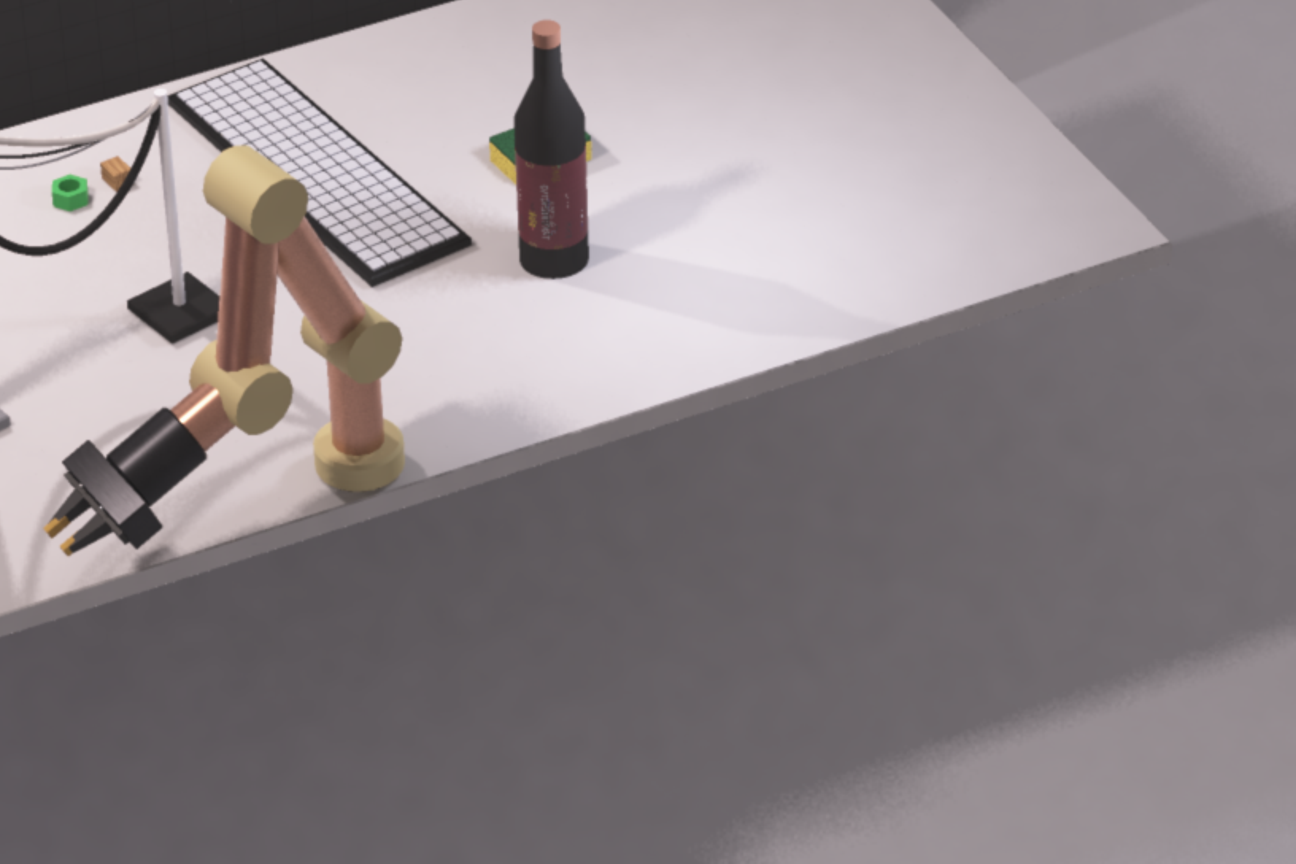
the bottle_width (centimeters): 7
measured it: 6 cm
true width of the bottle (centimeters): 6
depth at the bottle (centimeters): 433
